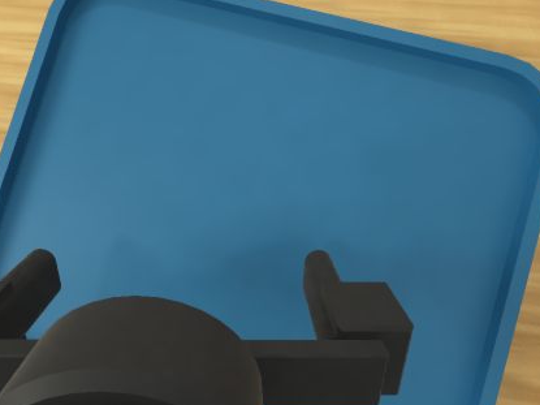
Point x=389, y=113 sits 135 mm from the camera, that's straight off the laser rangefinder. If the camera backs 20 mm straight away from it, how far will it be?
It works out to 155 mm.

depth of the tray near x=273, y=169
It's 134 mm away.

